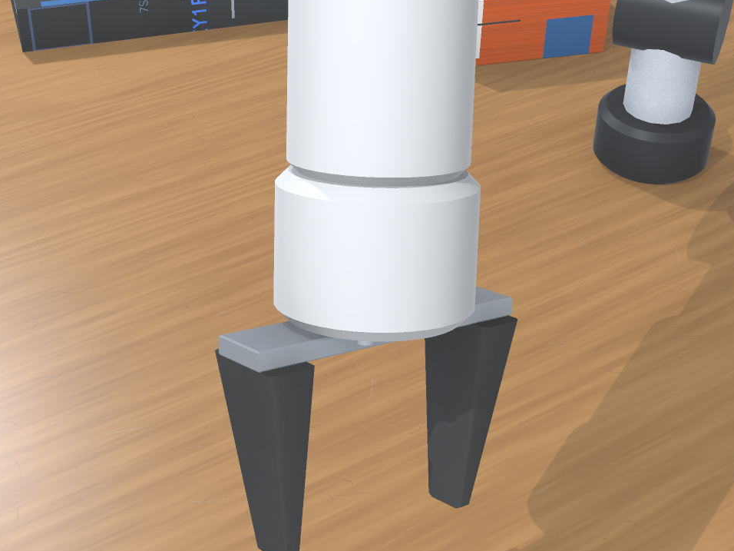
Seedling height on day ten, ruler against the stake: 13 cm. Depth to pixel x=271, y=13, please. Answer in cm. It's roughly 97.6 cm from the lens.
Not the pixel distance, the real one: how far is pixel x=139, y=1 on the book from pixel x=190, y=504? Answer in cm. About 44.2 cm.
